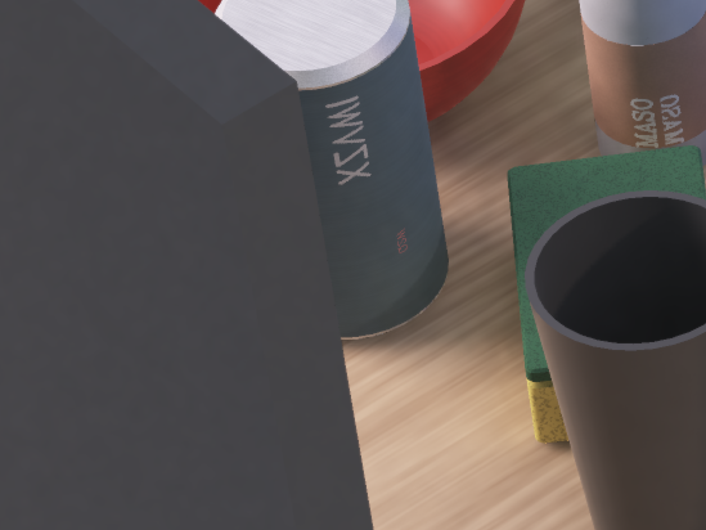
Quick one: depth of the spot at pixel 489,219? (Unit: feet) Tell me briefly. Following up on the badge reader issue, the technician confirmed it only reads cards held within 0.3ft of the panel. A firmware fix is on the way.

The spot at pixel 489,219 sits 7.3ft from the camera.

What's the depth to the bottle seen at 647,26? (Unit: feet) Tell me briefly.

The bottle seen at 647,26 has a depth from the camera of 7.2ft.

